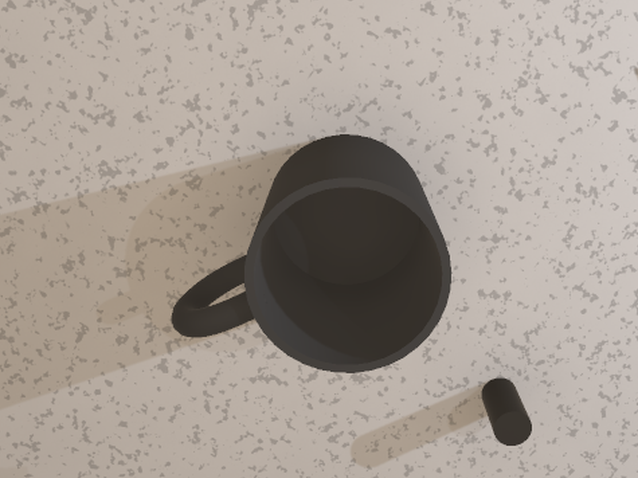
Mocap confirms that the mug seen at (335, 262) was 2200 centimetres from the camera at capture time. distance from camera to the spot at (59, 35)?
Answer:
31.5 centimetres
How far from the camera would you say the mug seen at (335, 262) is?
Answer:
About 33.5 centimetres, going by the photo. Is 2200 centimetres a typo?
